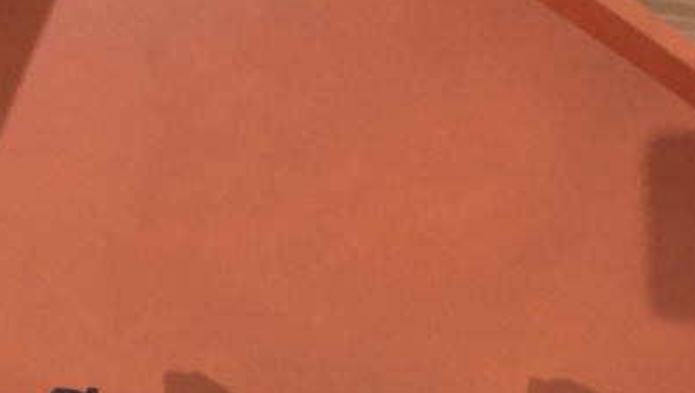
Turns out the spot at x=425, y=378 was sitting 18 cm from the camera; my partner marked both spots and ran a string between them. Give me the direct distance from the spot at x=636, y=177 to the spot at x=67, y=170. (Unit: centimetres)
Straight line: 13.6 cm.
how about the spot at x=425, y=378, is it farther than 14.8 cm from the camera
Yes
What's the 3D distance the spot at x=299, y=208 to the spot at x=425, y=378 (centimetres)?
Straight line: 5.6 cm.
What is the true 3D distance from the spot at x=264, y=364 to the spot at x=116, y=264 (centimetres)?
It comes to 4.5 cm.
